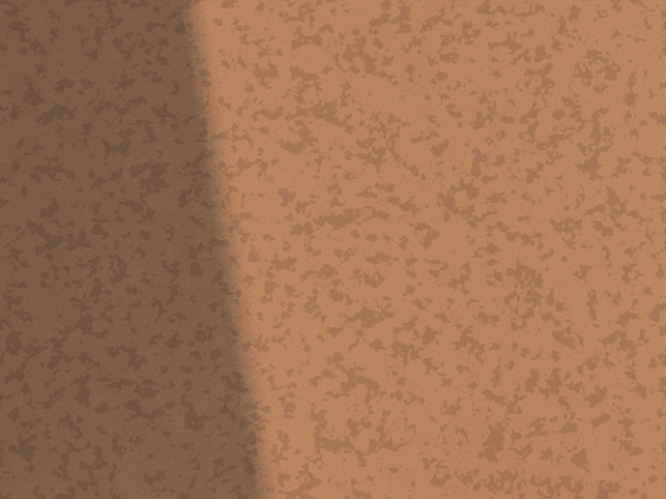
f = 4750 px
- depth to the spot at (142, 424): 1.05 m
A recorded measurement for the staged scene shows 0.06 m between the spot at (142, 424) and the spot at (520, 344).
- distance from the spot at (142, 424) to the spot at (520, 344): 0.06 m
